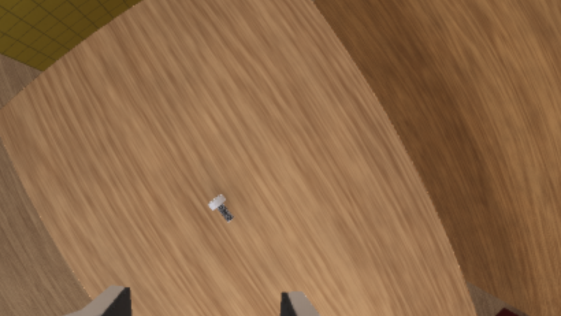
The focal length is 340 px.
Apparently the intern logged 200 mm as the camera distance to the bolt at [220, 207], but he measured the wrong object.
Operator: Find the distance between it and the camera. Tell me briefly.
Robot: Estimated at 421 mm.
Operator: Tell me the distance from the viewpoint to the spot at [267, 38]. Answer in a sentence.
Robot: It's roughly 444 mm from the lens.
